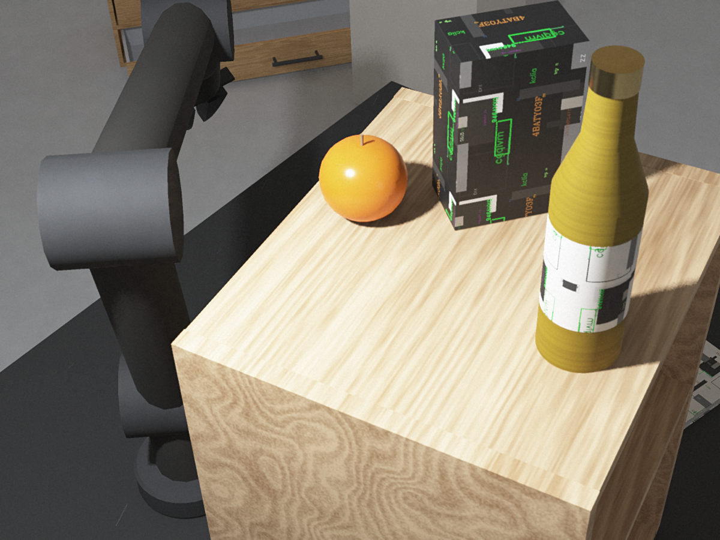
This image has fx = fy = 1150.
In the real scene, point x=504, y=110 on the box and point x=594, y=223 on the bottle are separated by 16.7 cm, point to point.
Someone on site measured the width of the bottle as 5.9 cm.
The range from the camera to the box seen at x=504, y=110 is 83.7 cm.
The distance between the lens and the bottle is 70 cm.
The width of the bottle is 5.9 cm.
